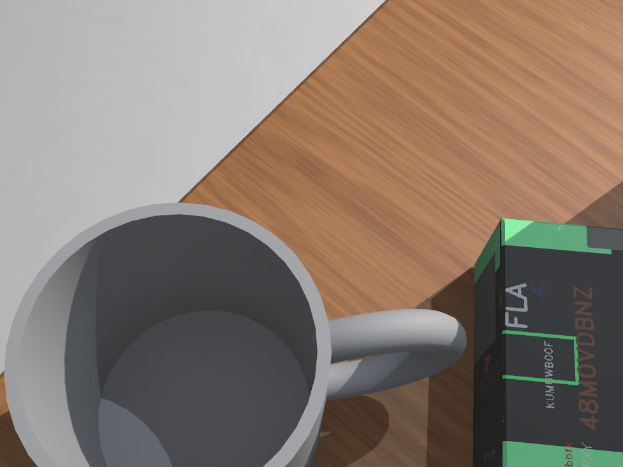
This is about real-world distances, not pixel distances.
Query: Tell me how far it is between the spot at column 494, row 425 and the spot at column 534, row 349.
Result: 2.3 cm
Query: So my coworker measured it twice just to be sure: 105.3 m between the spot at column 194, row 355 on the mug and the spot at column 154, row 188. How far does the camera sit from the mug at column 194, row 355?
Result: 23.9 cm
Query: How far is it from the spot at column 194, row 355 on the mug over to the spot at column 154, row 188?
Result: About 105.3 cm, going by the photo. Is 105.3 m a typo?
